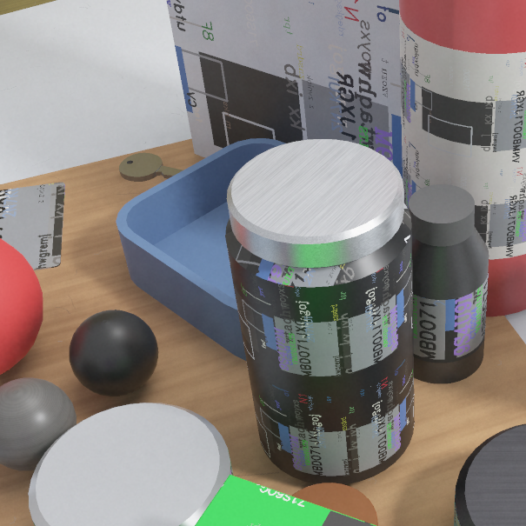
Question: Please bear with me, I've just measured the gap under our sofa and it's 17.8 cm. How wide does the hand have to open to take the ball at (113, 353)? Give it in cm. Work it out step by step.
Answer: Depth ≈ 49.2 cm
Edges: (69, 352), (157, 352)
Size in the image = 157 - 69 = 88 px
Focal length ≈ 1020 px
Physical size = depth × size in the image / focal length = 49.2 × 88 / 1020 = 4.2 cm
